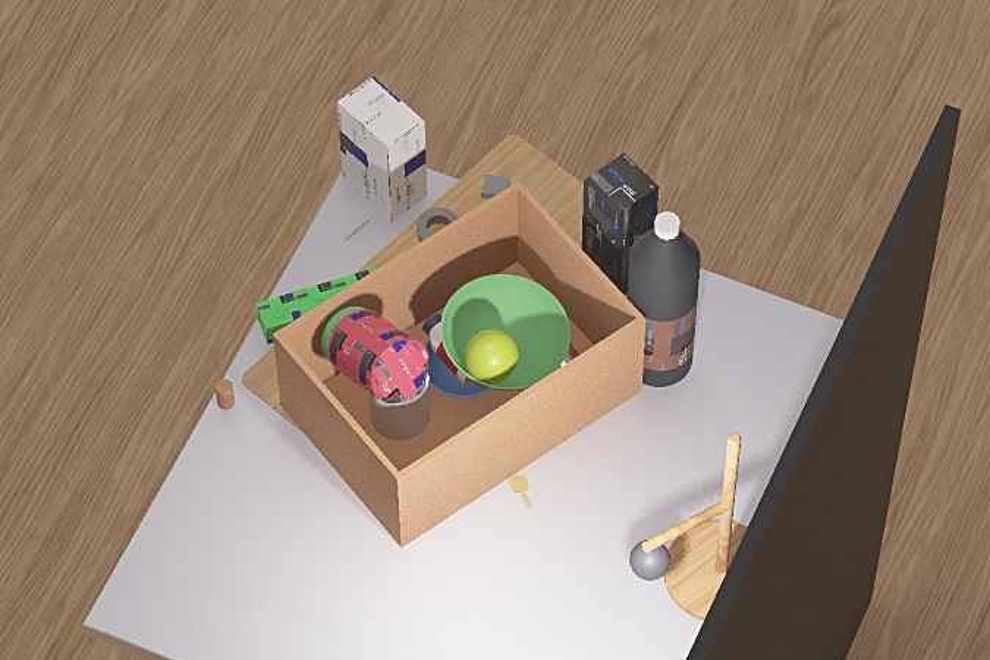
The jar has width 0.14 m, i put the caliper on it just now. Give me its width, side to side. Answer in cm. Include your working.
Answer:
True span ≈ 14.0 cm (as stated)
No estimate is needed, so the answer is 14.0 cm.
